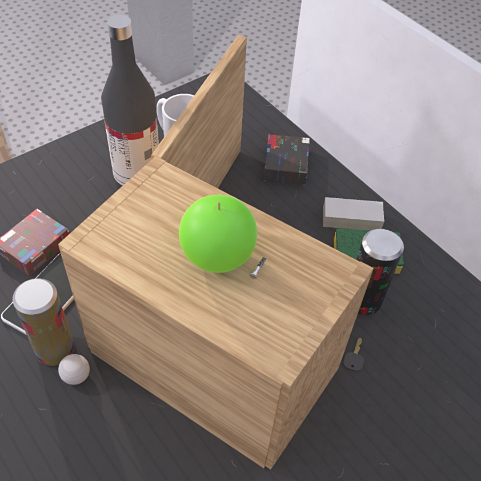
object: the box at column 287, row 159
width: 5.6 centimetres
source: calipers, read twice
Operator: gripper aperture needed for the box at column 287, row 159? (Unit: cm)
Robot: Using the given value, 5.6 cm.
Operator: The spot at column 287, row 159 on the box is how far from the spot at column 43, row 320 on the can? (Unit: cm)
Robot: It comes to 40.9 cm.
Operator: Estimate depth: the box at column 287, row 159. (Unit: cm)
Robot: 86.3 cm.
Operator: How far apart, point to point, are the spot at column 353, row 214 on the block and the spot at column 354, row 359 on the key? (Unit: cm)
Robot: 20.1 cm
